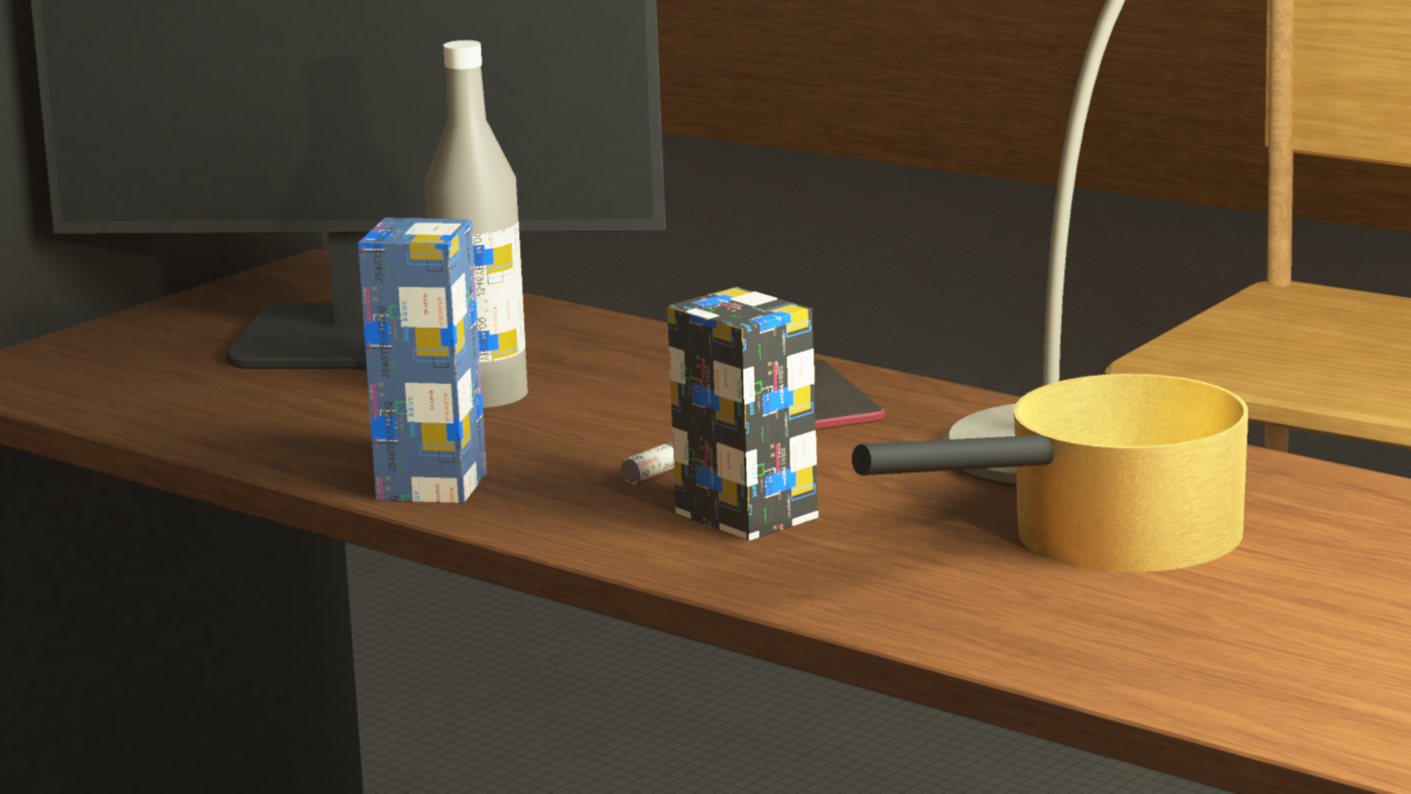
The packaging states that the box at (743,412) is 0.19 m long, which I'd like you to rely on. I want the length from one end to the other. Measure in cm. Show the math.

Physical size = 19.0 cm (as stated)
There's nothing to calculate: the length is 19.0 cm.
